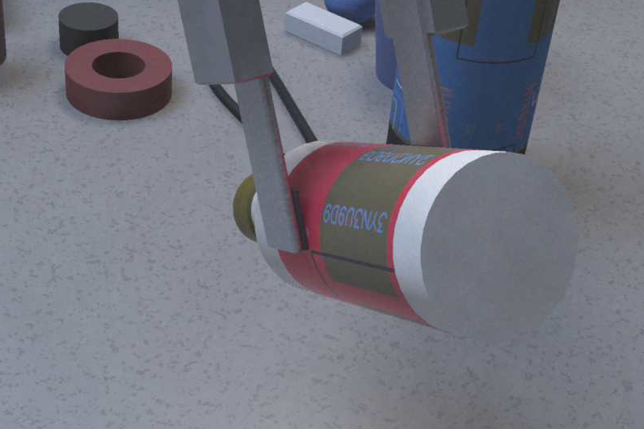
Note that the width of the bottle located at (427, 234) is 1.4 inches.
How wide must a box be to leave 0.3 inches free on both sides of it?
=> 2 inches
